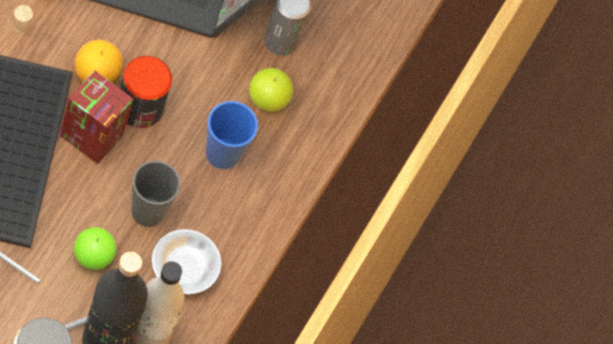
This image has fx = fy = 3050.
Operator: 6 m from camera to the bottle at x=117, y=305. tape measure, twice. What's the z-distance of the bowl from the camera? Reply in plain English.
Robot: That's 6.38 m.
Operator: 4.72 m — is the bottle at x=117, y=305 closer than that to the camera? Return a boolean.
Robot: False
